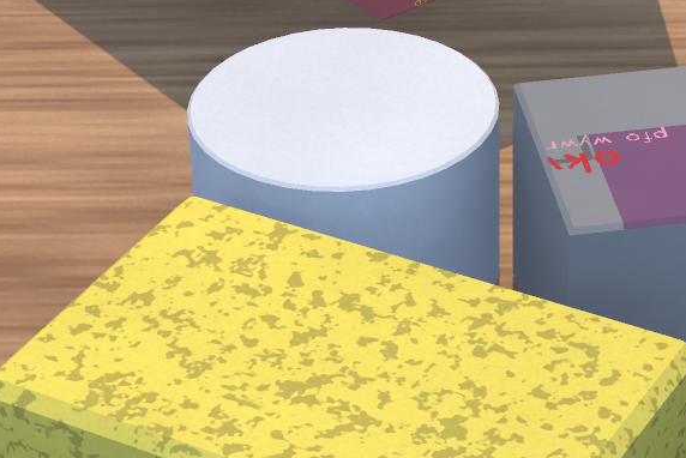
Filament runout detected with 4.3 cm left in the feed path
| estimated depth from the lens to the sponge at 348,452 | 37.1 cm |
